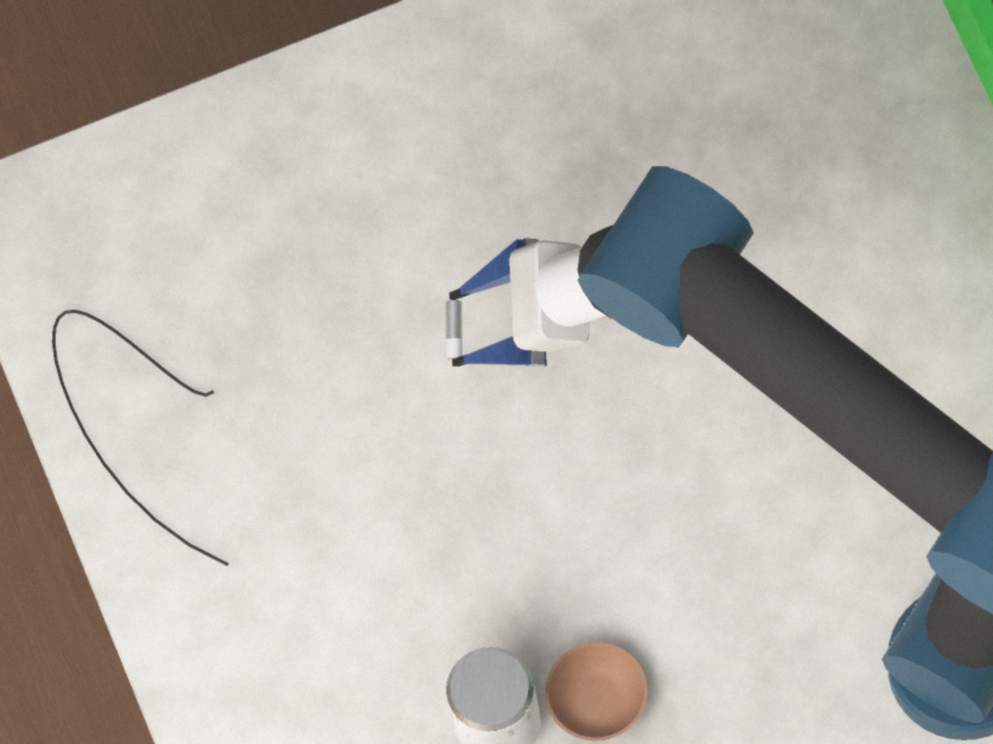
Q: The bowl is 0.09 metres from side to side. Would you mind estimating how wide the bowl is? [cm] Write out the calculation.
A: Physical size = 9.0 cm (as stated)
No estimate is needed, so the answer is 9.0 cm.
